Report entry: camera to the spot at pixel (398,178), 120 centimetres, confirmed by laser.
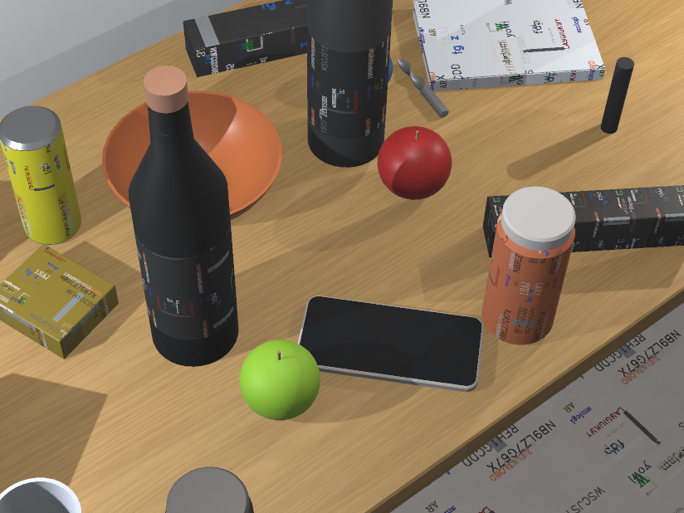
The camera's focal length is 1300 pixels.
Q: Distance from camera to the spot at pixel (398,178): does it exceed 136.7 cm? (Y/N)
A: N
